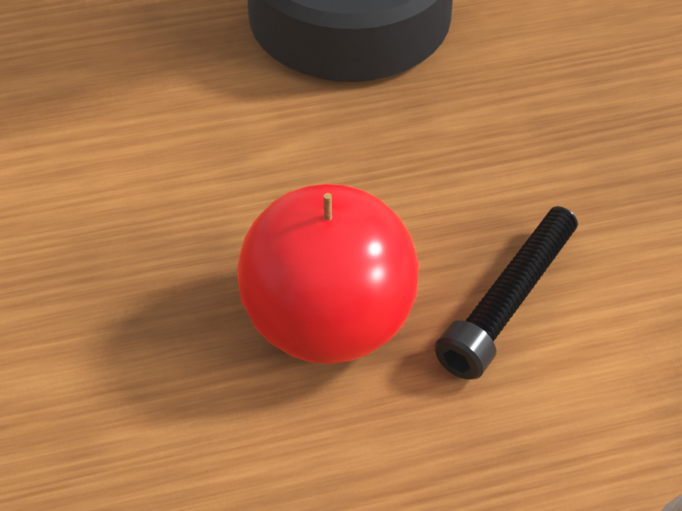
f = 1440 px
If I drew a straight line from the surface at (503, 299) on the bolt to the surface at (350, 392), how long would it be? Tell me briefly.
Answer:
Straight line: 61 millimeters.
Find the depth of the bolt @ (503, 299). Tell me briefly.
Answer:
Depth: 485 millimeters.
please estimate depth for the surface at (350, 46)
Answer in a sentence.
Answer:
That's 556 millimeters.
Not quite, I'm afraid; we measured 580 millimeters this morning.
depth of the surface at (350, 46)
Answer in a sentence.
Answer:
It's 580 millimeters away.
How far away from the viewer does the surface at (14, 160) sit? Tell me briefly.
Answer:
570 millimeters.
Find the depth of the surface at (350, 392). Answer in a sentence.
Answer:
It's 498 millimeters away.
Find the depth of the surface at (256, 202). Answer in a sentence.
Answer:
It's 556 millimeters away.
